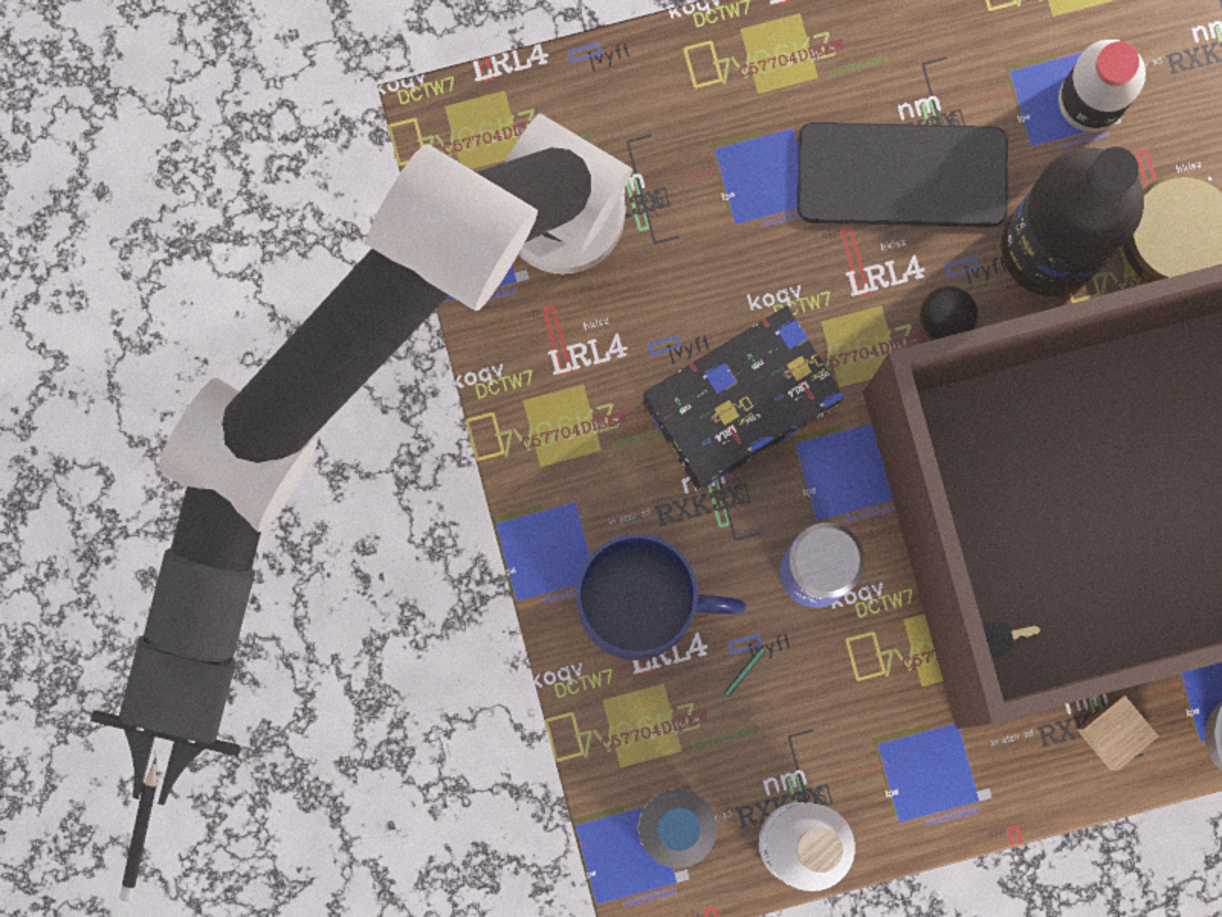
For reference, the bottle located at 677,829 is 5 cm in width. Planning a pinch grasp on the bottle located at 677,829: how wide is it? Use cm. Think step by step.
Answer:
True span = 5.0 cm, as given
So the width is 5.0 cm.
